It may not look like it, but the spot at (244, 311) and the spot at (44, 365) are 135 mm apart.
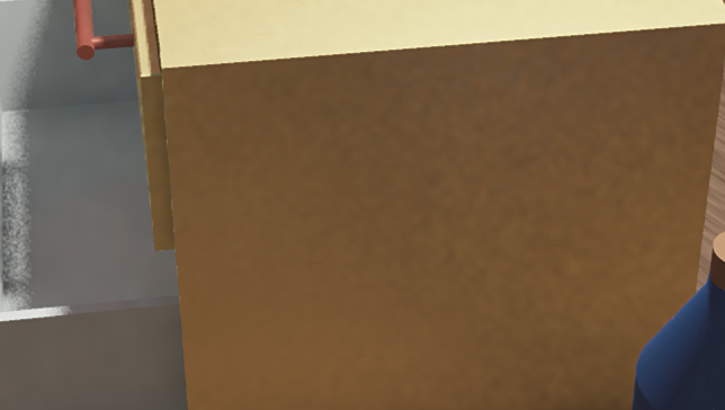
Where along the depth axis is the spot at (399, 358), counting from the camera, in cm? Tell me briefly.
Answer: The camera is 122 centimeters from the spot at (399, 358).
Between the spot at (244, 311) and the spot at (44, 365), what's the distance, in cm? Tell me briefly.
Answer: You said it's 13.5 centimeters.
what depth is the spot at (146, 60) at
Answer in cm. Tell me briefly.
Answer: Depth: 111.3 centimeters.
